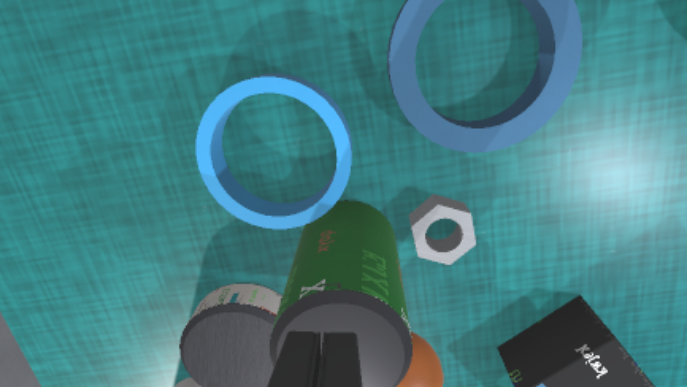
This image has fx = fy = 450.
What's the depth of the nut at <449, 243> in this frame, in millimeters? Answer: about 300 millimeters
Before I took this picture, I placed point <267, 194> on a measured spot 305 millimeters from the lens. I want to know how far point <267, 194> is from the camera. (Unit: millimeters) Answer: 305 millimeters
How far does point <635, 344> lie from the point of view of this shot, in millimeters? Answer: about 333 millimeters
